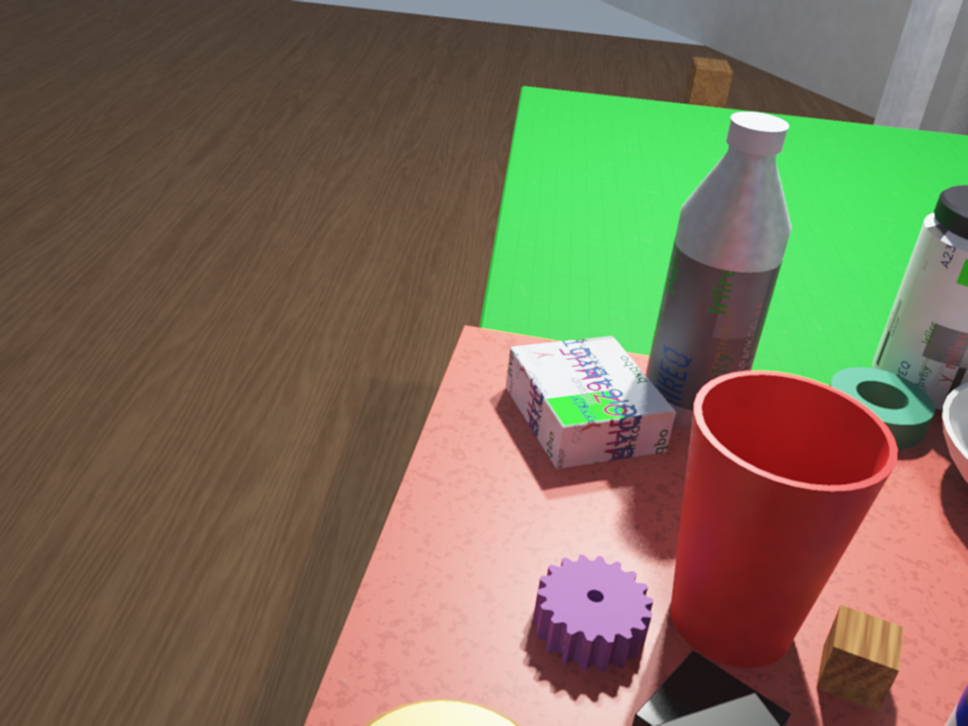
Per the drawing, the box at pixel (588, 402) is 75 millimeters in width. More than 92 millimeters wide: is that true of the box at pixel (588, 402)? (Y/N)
N
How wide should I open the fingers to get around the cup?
64 millimeters
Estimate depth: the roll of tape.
557 millimeters
